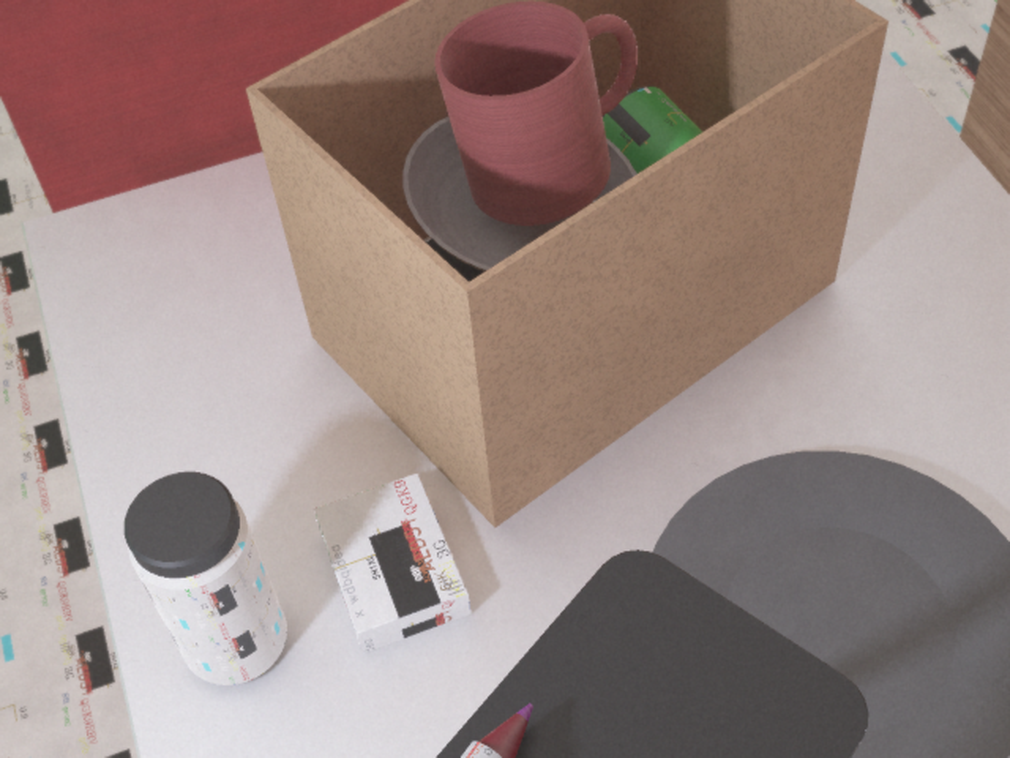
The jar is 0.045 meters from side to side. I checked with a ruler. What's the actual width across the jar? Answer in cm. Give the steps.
True size = 4.5 cm, as given
So the width is 4.5 cm.
